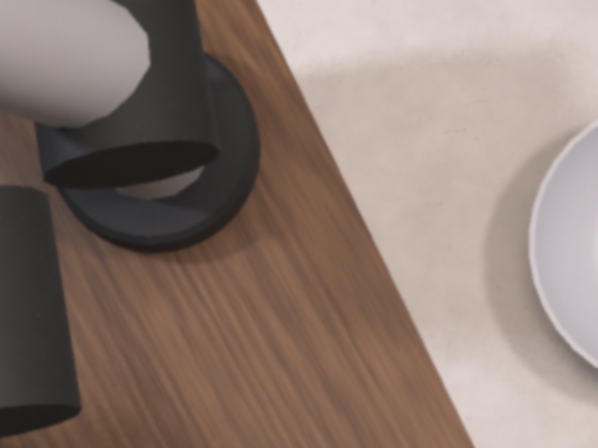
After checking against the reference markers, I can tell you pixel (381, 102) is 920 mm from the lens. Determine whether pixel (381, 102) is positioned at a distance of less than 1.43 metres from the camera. Yep
